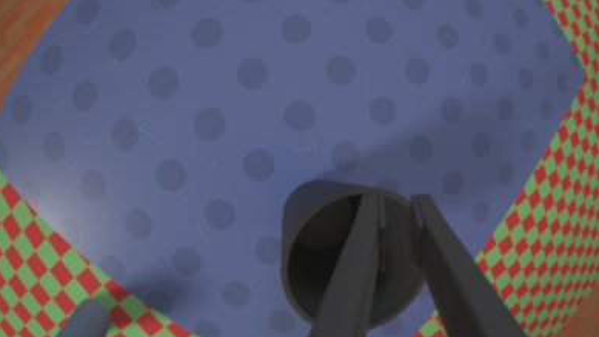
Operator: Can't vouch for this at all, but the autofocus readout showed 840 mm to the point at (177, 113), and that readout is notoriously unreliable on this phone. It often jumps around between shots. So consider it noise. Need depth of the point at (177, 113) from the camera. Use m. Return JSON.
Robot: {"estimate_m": 0.216}
